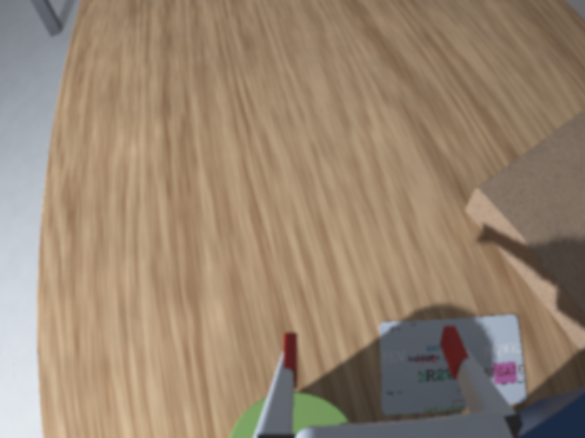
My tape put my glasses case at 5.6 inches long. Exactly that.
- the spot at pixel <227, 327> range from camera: 9.9 inches
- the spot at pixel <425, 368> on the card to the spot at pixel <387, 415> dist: 1.3 inches
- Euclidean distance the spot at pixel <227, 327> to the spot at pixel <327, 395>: 2.8 inches
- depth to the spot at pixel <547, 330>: 9 inches
